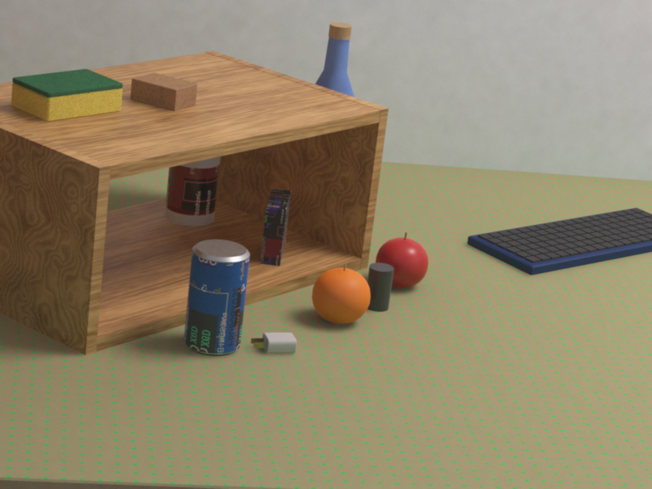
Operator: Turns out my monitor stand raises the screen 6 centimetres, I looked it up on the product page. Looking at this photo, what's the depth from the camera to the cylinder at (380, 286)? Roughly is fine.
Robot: 219 centimetres or so.
